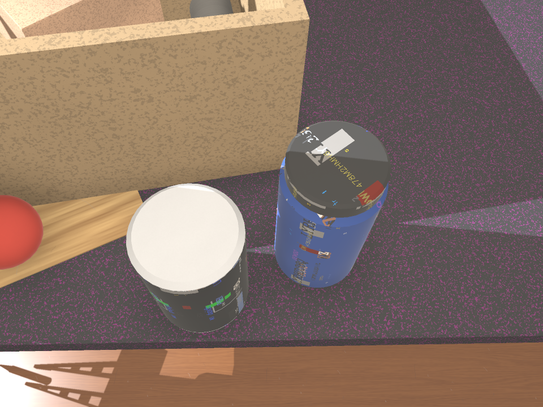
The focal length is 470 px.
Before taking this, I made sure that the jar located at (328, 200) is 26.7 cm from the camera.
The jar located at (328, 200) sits 26.7 cm from the camera.
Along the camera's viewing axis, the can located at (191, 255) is 28 cm out.
